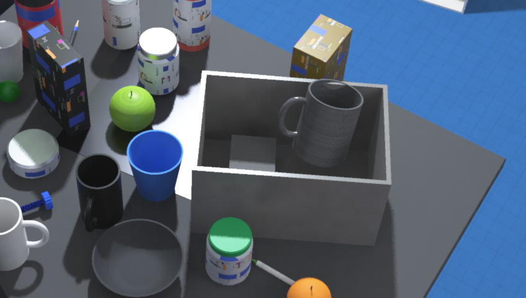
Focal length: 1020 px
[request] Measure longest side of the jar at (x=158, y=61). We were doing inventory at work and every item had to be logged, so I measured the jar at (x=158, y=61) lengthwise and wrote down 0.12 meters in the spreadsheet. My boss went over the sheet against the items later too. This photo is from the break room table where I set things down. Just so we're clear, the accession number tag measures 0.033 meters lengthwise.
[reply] 0.12 meters
